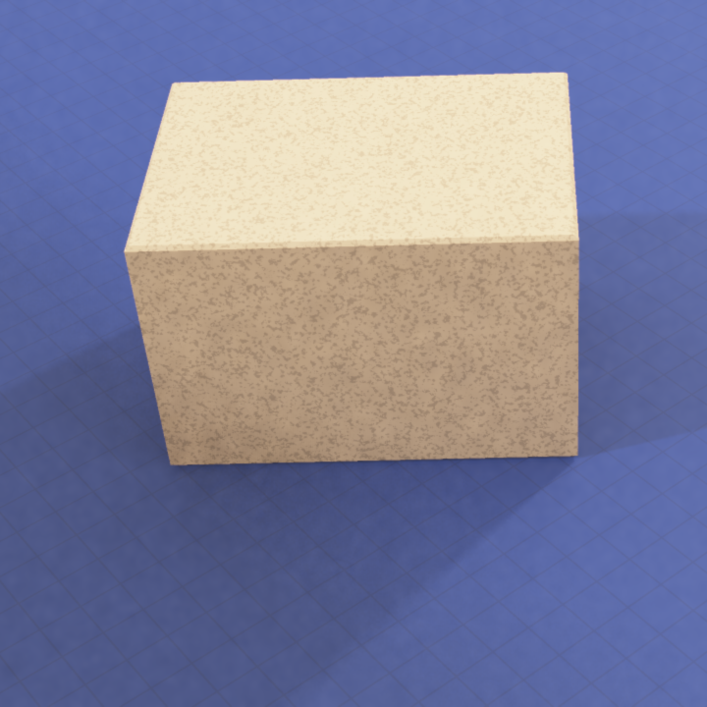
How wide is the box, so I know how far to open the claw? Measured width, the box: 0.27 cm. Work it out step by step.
0.27 cm can't be right, so I'll go by the picture.
Depth ~ 30.5 cm
Endpoints: (128, 274), (578, 264)
Span in the image = sqrt((578 - 128)**2 + (274 - 264)**2) = 450 px
Focal length ~ 1640 px
Actual span = depth * span in the image / focal length = 30.5 * 450 / 1640 = 8.4 cm
